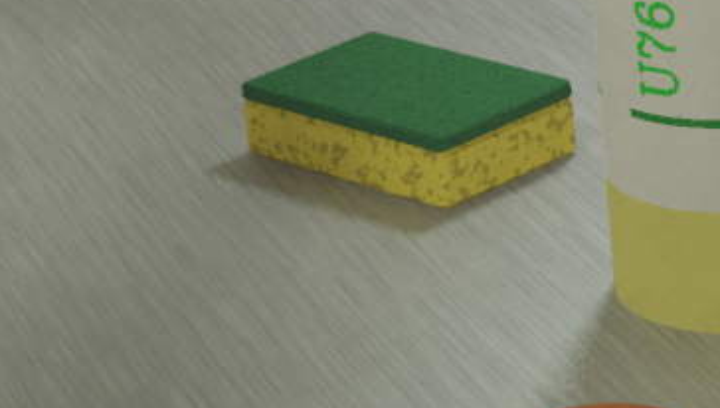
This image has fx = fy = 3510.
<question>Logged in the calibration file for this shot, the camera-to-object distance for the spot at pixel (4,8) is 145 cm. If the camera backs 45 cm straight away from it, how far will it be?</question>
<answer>190 cm.</answer>
